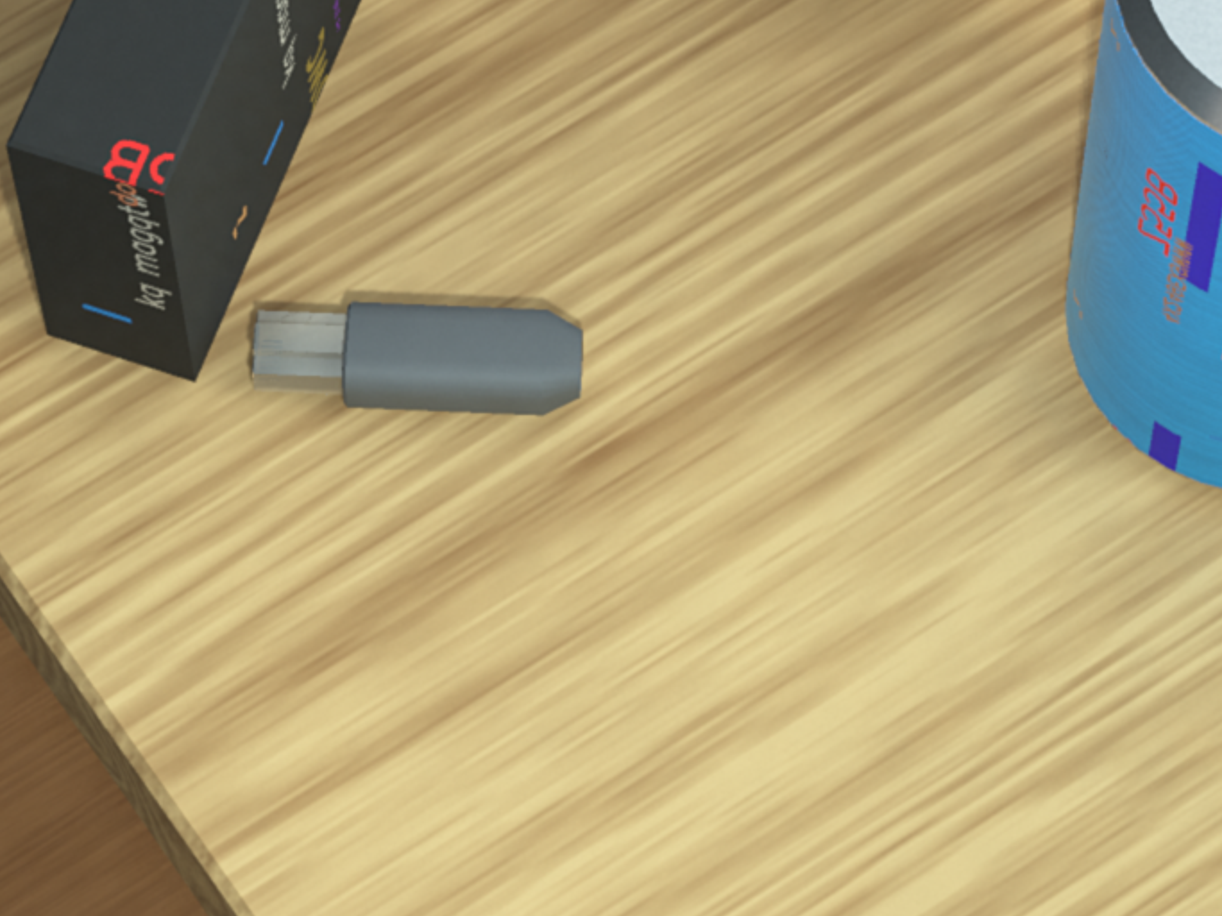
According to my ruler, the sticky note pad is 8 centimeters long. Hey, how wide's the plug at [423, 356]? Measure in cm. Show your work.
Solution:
Distance from the camera ~ 94.1 cm
Opposite edges: (415, 408), (419, 305)
Size in the image = sqrt((419 - 415)**2 + (408 - 305)**2) = 103 px
Focal length ~ 5730 px
Physical size = distance from the camera * size in the image / focal length = 94.1 * 103 / 5730 = 1.7 cm
